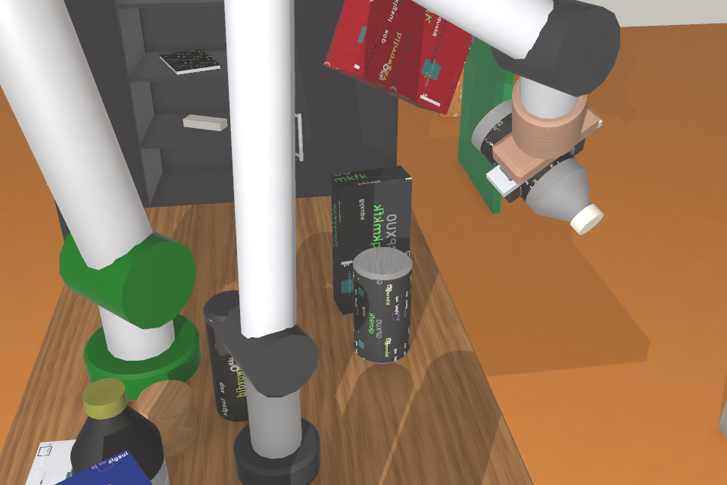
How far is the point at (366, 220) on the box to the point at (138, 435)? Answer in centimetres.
about 40.3 cm
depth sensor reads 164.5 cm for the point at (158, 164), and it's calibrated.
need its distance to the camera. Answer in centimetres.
164.5 cm
